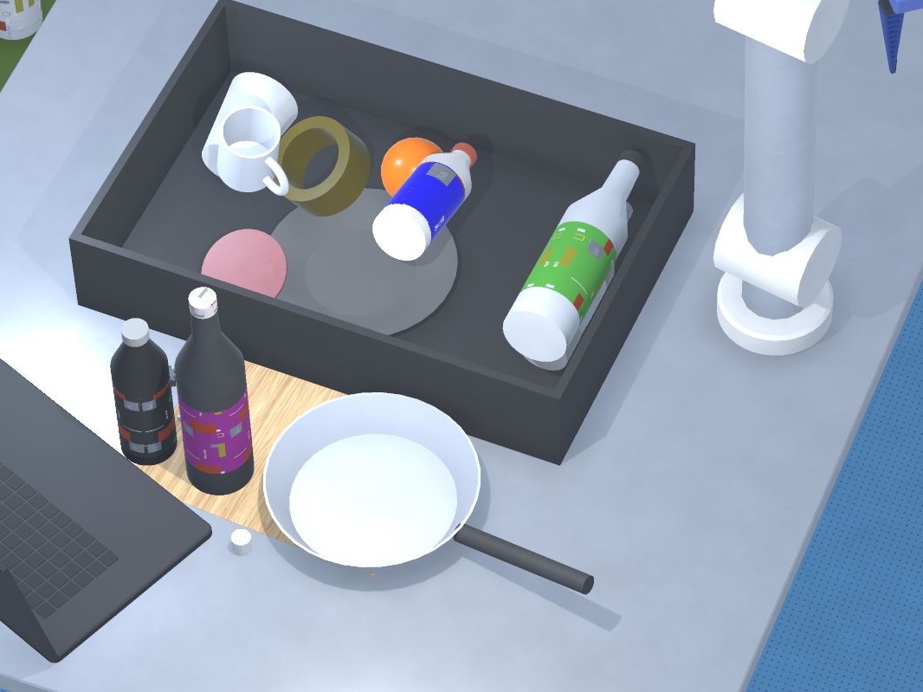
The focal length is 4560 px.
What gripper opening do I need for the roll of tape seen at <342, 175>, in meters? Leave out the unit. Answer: 0.11
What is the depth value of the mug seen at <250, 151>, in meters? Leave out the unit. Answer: 5.26
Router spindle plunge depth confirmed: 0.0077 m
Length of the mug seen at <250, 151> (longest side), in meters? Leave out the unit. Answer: 0.1
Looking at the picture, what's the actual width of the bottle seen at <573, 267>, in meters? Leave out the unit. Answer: 0.08
